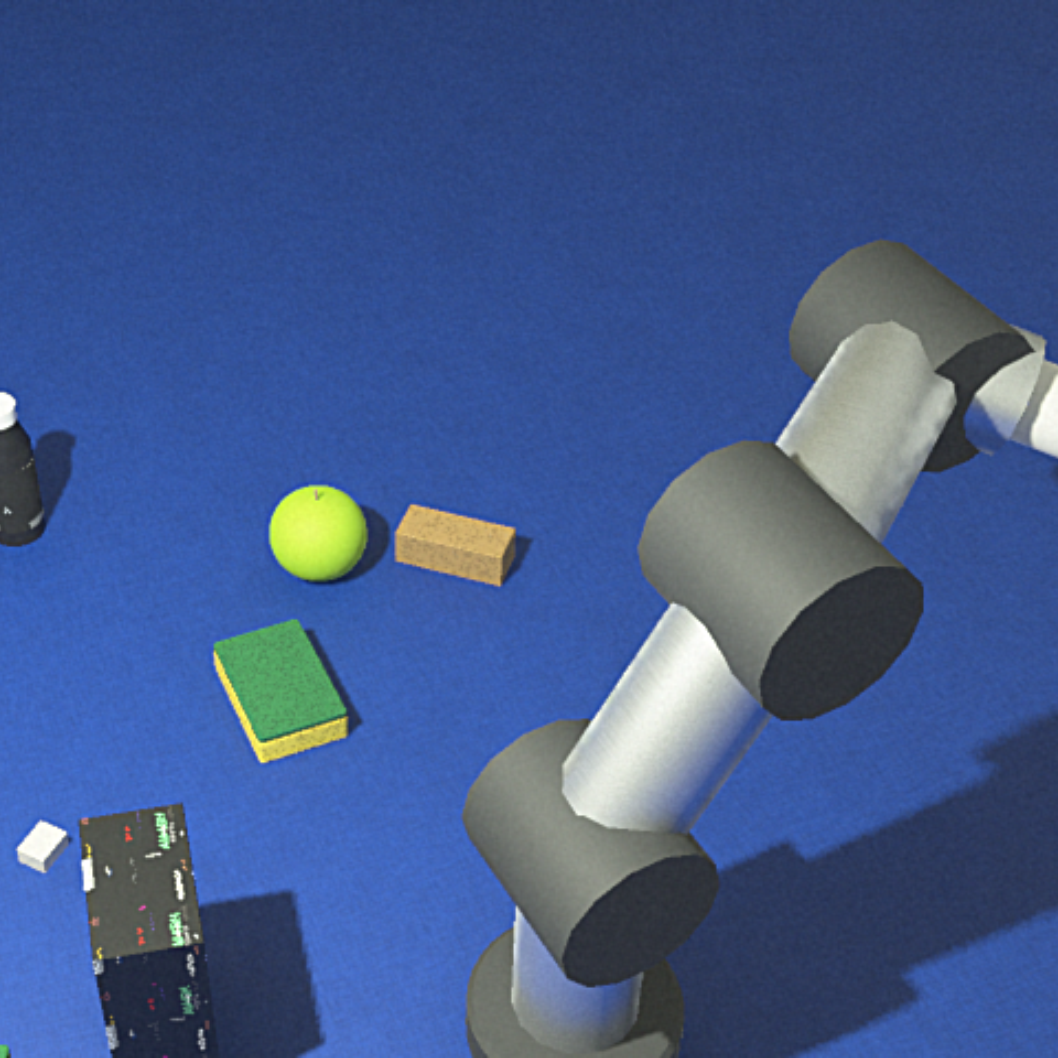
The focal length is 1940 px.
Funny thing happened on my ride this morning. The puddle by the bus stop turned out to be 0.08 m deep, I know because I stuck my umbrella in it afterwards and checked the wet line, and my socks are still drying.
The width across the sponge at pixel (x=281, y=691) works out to 0.07 m.
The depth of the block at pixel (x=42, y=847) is 1.32 m.
